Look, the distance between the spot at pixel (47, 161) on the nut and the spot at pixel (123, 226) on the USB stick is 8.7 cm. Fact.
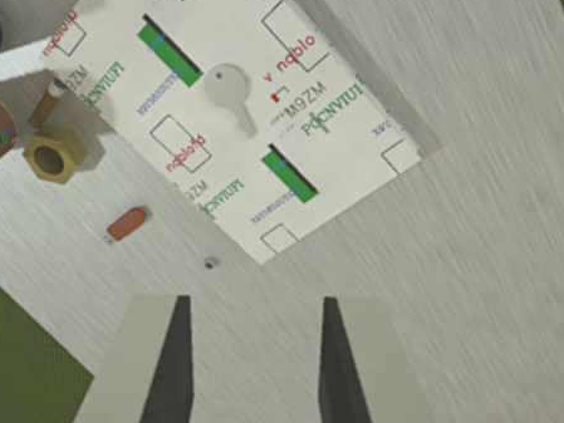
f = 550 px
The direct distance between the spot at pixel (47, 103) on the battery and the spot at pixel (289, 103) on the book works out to 19.8 cm.
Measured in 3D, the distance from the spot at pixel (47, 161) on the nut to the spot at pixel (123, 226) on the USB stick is 8.7 cm.
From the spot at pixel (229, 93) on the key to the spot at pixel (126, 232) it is 18.2 cm.
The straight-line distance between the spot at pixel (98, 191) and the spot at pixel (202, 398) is 28.9 cm.
